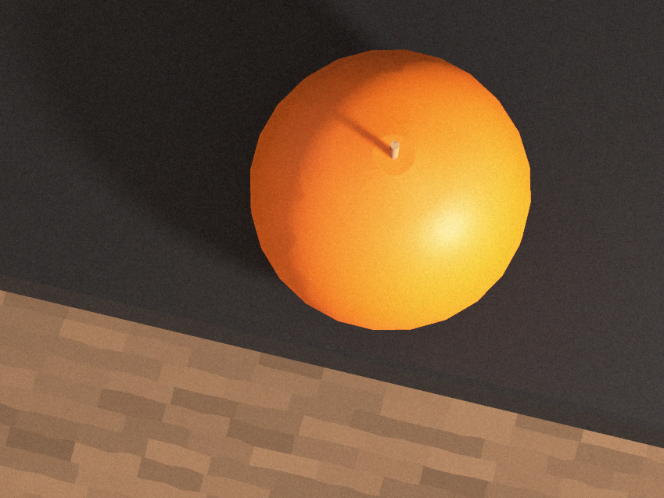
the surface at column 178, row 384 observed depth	69.3 inches
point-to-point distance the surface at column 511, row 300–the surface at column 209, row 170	4.1 inches
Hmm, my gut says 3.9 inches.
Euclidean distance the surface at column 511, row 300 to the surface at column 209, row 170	4.1 inches
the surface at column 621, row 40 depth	32.5 inches
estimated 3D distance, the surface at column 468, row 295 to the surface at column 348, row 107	2.6 inches
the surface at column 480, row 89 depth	29.9 inches
